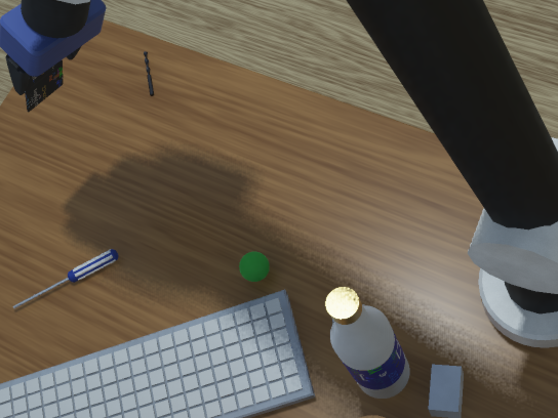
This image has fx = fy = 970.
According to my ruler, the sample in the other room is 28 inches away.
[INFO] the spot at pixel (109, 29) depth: 53.7 inches
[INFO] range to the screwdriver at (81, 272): 46.9 inches
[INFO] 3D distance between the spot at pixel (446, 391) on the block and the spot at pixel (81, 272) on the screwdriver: 18.6 inches
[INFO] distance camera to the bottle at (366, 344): 35.7 inches
